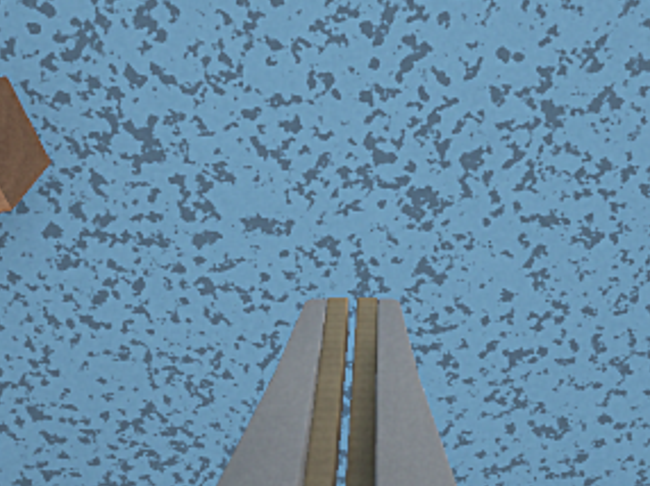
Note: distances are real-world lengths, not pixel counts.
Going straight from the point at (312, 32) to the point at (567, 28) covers 0.06 m.
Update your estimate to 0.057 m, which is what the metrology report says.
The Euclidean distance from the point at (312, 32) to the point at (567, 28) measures 0.057 m.
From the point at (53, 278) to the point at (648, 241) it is 0.157 m.
